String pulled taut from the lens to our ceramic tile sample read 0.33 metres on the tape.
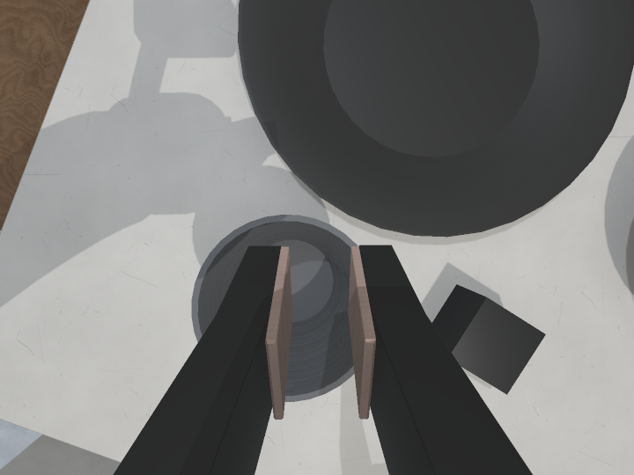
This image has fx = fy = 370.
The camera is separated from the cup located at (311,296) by 0.255 metres.
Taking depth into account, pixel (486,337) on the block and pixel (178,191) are 0.218 metres apart.
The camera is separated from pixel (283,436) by 0.264 metres.
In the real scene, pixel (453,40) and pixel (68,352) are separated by 0.338 metres, point to point.
